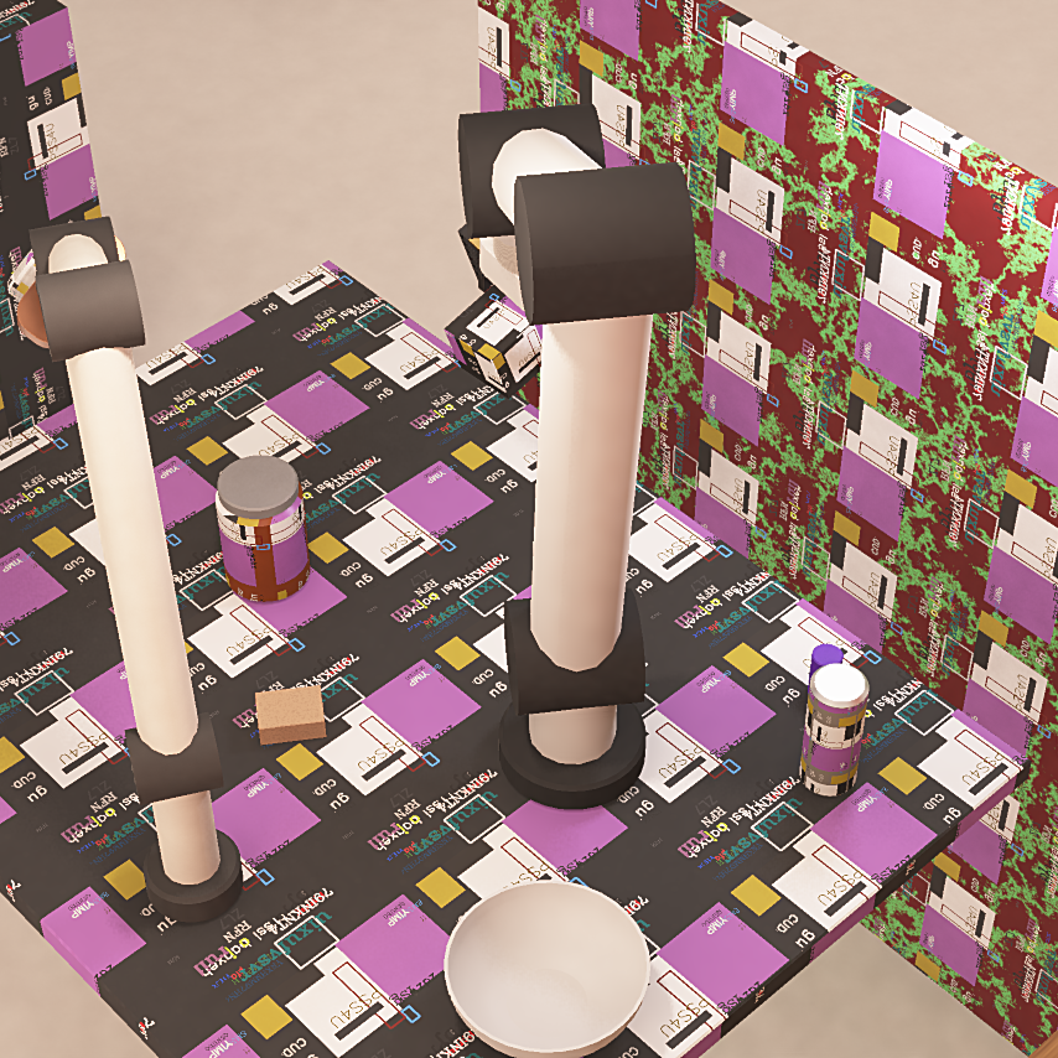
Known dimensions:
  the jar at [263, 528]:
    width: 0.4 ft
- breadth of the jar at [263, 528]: 0.4 ft
